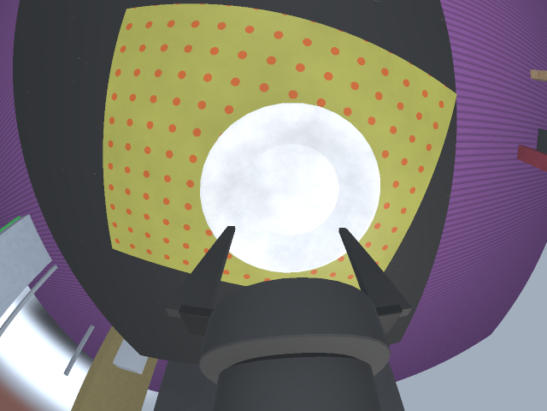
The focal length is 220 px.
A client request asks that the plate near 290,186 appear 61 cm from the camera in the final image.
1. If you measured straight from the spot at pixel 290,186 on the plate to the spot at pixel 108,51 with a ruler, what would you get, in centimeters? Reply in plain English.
Taking depth into account, the spot at pixel 290,186 on the plate and the spot at pixel 108,51 are 24.5 cm apart.
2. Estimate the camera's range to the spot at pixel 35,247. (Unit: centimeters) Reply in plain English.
In camera coordinates, the spot at pixel 35,247 has a depth of 128.8 cm.
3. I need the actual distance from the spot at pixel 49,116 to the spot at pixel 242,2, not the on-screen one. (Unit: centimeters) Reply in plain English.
Straight-line distance, the spot at pixel 49,116 to the spot at pixel 242,2: 27.6 cm.
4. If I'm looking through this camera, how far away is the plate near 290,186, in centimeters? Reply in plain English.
In camera coordinates, the plate near 290,186 has a depth of 20.3 cm.
